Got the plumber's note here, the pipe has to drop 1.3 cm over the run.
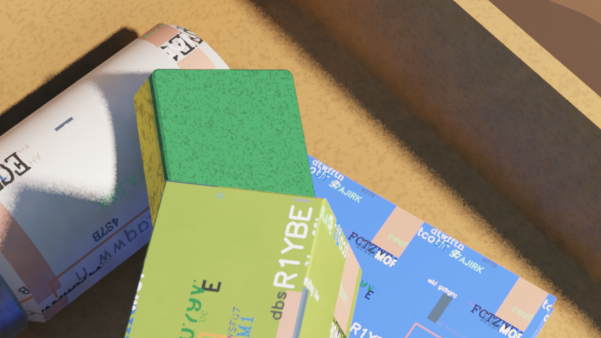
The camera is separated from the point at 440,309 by 65.8 cm.
